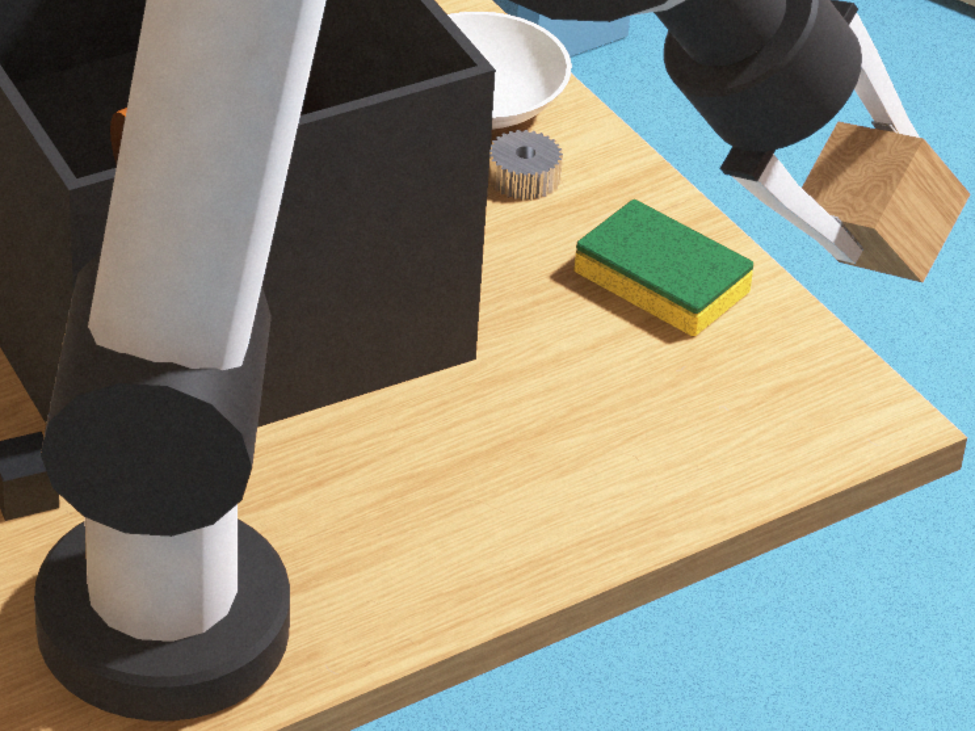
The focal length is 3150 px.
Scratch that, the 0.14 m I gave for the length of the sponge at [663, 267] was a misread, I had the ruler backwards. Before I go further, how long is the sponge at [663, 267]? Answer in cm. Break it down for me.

Depth ≈ 194.3 cm
Edge pixels: (595, 228), (733, 304)
Apparent size = sqrt((733 - 595)^2 + (304 - 228)^2) = 158 px
Actual size = depth * apparent size / focal length = 194.3 * 158 / 3150 = 9.7 cm
